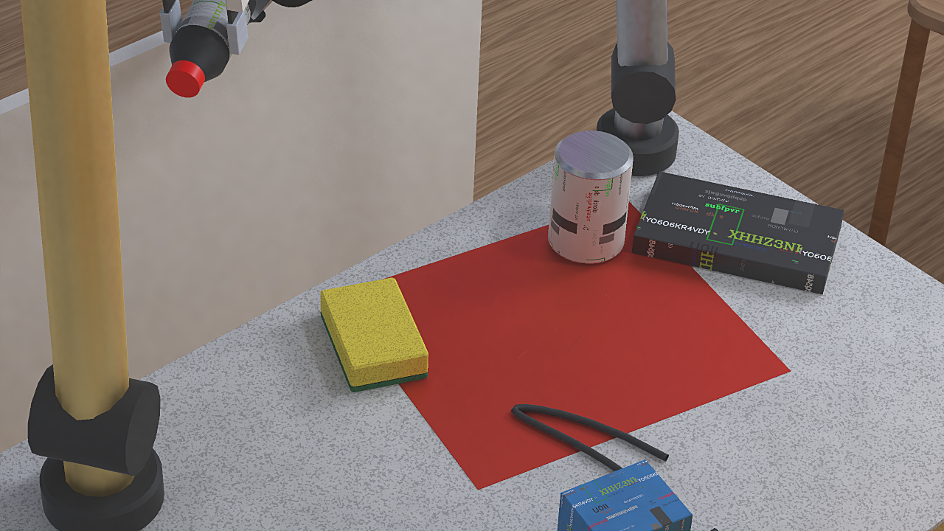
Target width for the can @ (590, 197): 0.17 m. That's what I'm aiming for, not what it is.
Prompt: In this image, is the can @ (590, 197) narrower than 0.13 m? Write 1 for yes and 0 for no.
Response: 1

